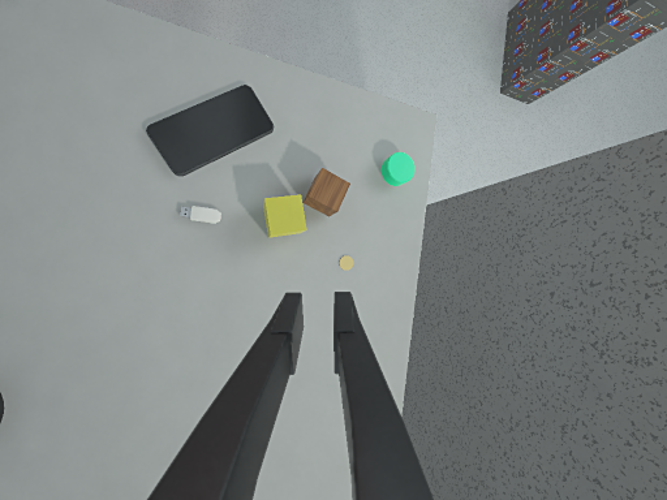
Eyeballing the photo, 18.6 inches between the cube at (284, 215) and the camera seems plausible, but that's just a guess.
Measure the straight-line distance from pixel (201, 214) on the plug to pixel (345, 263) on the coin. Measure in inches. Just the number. 8.1
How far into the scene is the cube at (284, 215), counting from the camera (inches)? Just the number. 13.7
